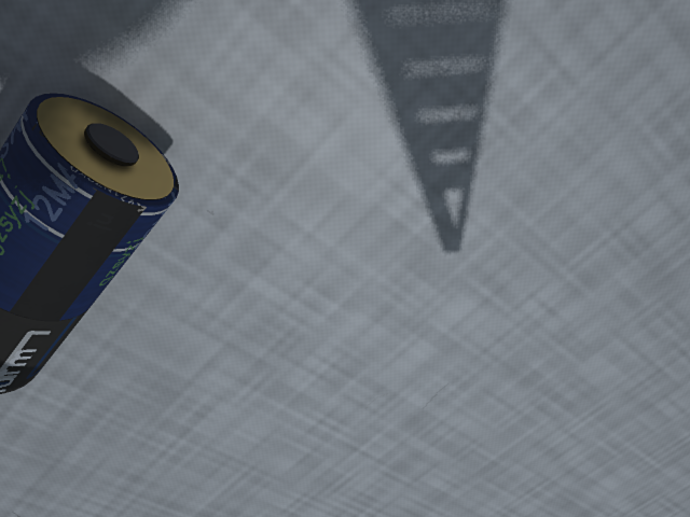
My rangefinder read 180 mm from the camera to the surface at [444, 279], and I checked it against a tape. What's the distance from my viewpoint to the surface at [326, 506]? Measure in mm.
The depth is 235 mm.
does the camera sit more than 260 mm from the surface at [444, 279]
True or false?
false
